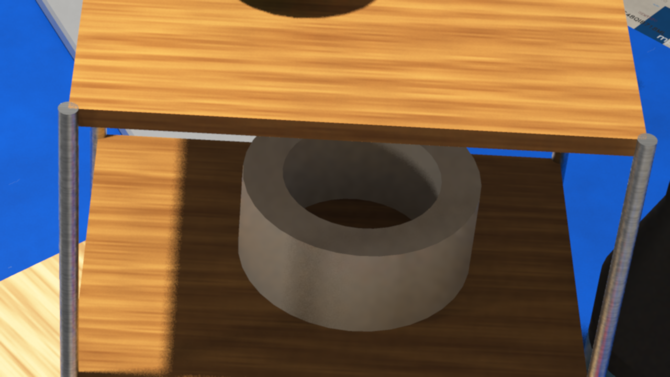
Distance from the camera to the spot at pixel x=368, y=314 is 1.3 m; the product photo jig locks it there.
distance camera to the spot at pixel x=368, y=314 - 1.3 m
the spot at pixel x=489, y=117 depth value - 1.154 m
